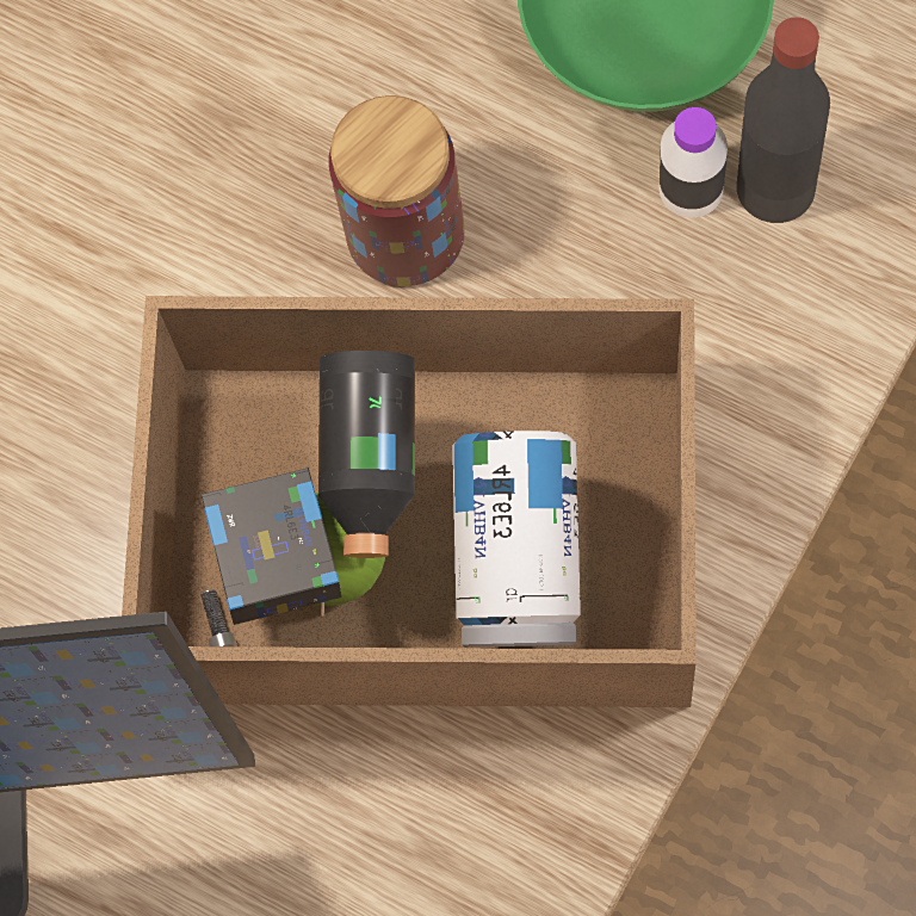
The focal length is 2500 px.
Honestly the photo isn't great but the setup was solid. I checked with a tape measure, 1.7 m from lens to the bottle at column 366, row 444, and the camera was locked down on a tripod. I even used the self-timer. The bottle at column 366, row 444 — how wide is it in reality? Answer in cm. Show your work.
Distance ≈ 170.0 cm (given)
Endpoints: (319, 454), (414, 454)
Apparent span = 414 - 319 = 95 px
True span = distance * apparent span / focal length = 170.0 * 95 / 2500 = 6.5 cm
